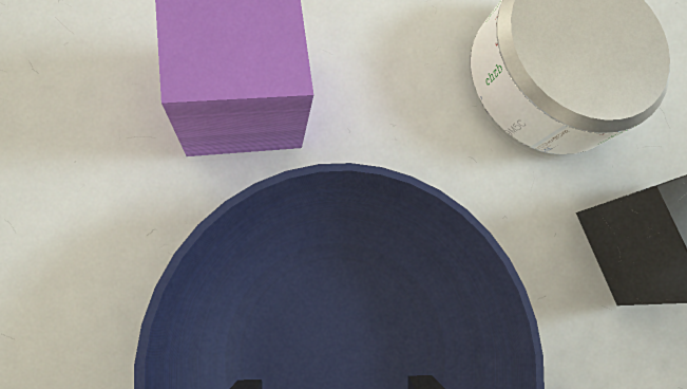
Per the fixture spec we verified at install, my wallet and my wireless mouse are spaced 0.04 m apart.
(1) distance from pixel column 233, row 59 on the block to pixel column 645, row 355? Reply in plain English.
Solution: About 0.217 m.
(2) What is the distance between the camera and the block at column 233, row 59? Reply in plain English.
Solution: Roughly 0.153 m.
